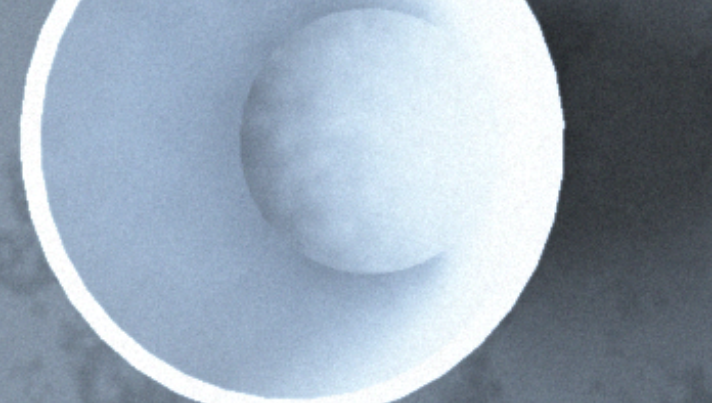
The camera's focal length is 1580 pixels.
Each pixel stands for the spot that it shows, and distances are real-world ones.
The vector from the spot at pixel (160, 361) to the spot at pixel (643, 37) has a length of 11.9 cm.
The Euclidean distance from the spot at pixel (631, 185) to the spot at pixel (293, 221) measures 6.6 cm.
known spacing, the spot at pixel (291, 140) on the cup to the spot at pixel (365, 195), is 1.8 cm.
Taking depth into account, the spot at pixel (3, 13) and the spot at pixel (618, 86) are 12.4 cm apart.
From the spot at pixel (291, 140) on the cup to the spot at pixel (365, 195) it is 1.8 cm.
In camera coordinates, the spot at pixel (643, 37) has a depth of 30.1 cm.
